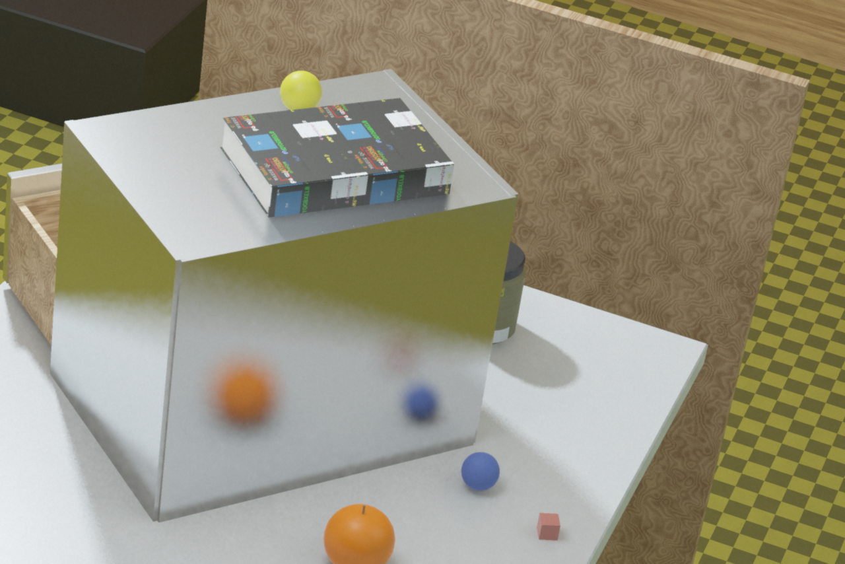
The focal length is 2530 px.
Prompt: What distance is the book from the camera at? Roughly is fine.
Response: 245 centimeters

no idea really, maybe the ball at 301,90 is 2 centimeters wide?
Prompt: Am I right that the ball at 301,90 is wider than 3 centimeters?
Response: yes

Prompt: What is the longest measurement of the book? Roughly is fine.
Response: 20 centimeters

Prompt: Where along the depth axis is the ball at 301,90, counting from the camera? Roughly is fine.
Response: 256 centimeters

